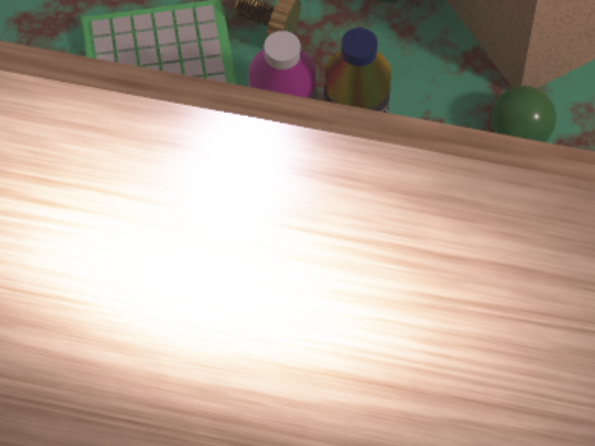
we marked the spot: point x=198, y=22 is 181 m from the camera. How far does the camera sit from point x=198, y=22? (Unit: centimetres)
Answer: Roughly 181 centimeters. The 181 m figure must have the wrong number or unit.
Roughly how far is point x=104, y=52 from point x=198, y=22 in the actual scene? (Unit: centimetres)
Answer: roughly 9 centimeters
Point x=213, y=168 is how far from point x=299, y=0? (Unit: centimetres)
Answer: roughly 61 centimeters
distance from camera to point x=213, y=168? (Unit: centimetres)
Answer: roughly 121 centimeters
